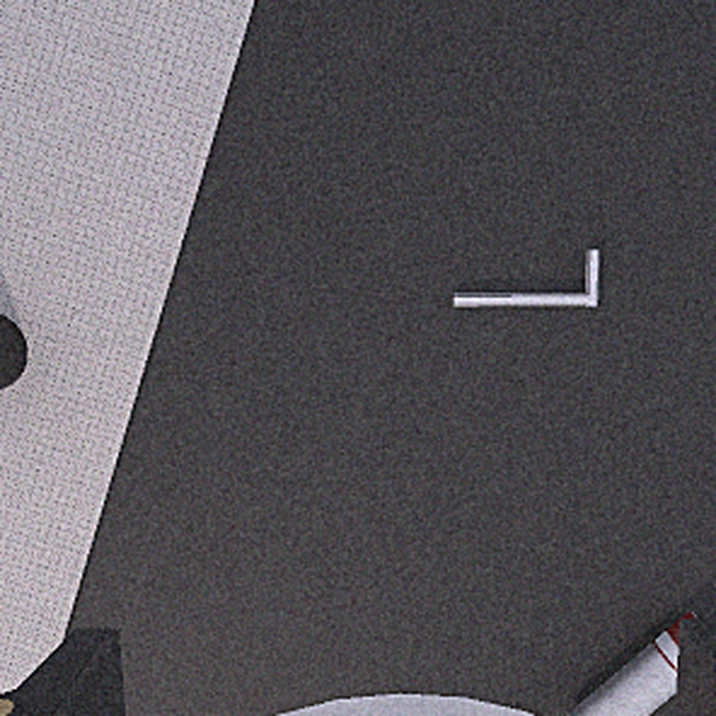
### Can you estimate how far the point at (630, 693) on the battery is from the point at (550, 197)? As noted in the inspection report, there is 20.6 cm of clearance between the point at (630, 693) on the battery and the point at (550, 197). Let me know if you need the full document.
20.6 cm.

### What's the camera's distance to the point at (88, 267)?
101.1 cm.

